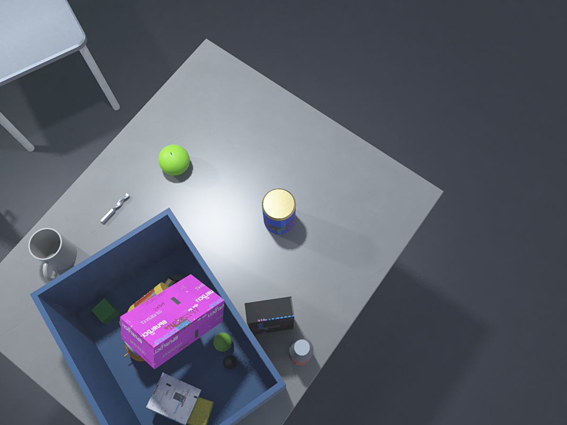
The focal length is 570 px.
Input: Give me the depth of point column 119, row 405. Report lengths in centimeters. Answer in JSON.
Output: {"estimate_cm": 110.9}
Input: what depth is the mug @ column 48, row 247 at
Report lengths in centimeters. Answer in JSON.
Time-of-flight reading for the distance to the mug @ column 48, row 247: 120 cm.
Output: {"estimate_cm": 120}
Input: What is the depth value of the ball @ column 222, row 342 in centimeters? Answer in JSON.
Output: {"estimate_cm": 110.2}
